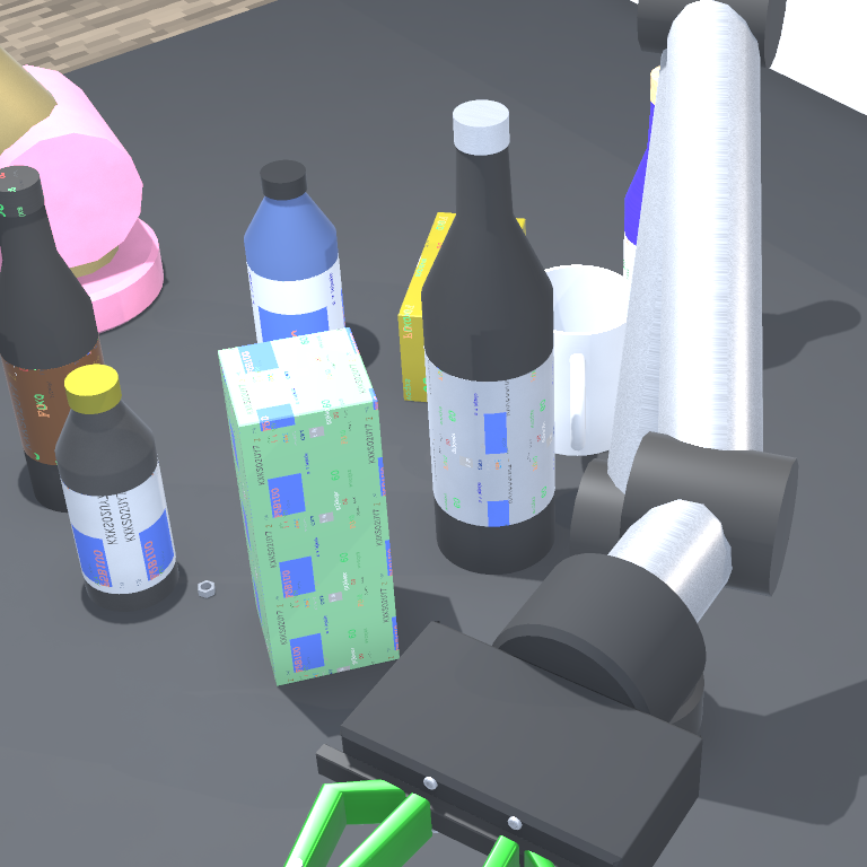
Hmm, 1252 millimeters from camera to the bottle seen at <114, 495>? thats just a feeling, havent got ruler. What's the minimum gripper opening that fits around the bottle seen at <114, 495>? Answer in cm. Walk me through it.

Distance from the camera ≈ 105.9 cm
Edge pixels: (66, 498), (160, 477)
Span in pixels = sqrt((160 - 66)^2 + (498 - 477)^2) = 96 px
Focal length ≈ 1820 px
Actual span = distance from the camera * span in pixels / focal length = 105.9 * 96 / 1820 = 5.6 cm
